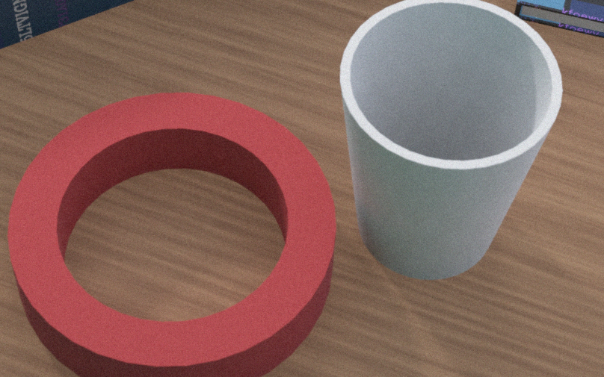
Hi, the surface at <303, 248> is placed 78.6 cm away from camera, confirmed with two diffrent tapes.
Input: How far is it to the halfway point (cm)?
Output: That comes to 39.3 cm.
